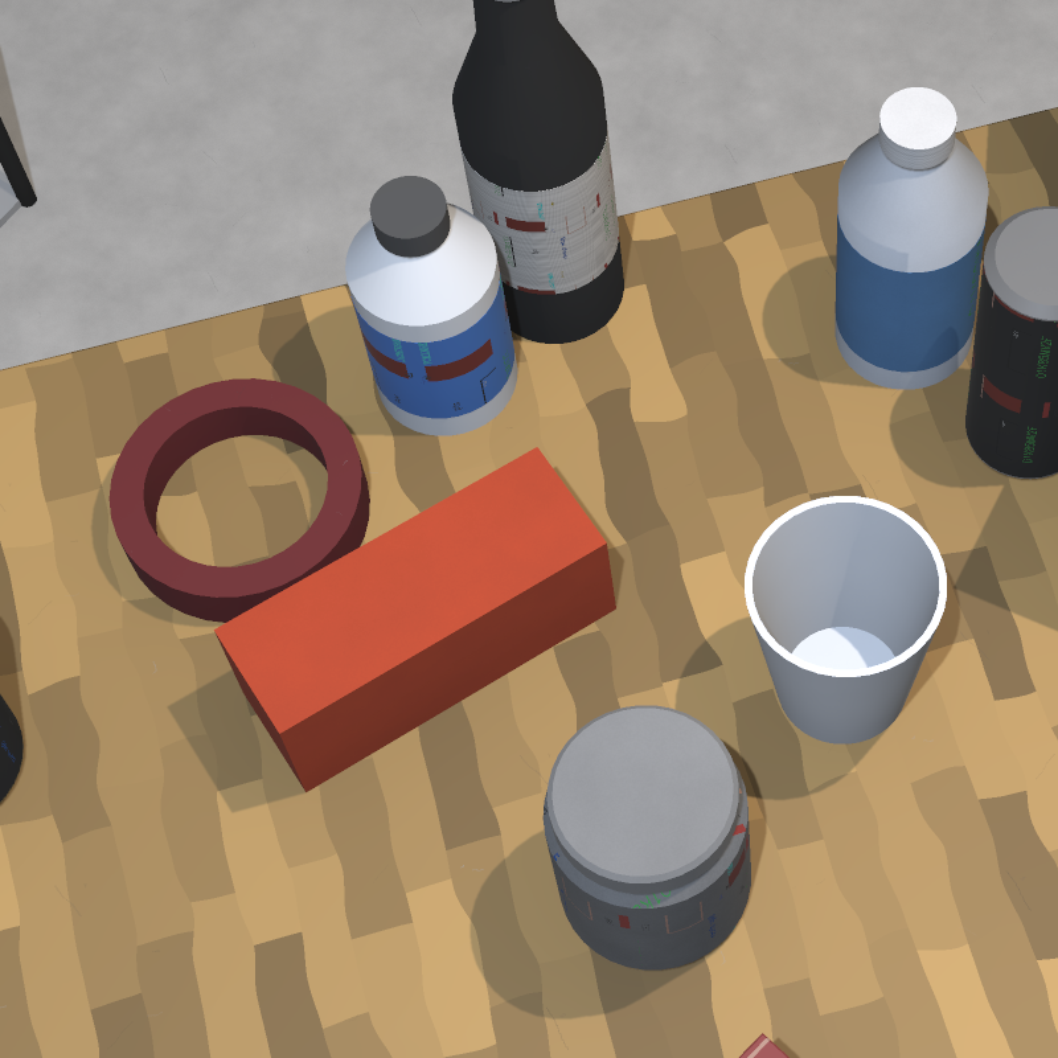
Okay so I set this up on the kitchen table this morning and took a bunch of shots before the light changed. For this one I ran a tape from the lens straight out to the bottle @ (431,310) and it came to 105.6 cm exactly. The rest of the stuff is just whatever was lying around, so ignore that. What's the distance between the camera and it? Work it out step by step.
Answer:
Depth = 105.6 cm, as given
No estimate is needed, so the answer is 105.6 cm.
